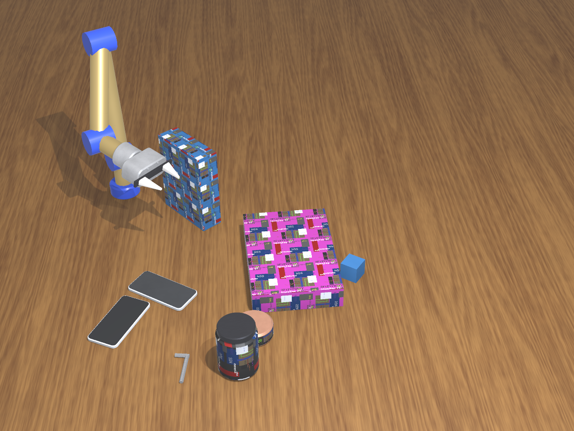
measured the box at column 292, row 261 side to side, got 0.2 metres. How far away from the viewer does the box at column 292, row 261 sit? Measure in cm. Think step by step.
Physical size: about 20.0 cm, as given
Edge pixels: (247, 263), (336, 256)
Size in pixels = sqrt((336 - 247)^2 + (263 - 256)^2) = 89 px
Focal length: about 860 px
Depth = focal length * physical size / size in pixels = 860 * 20.0 / 89 = 193.3 cm
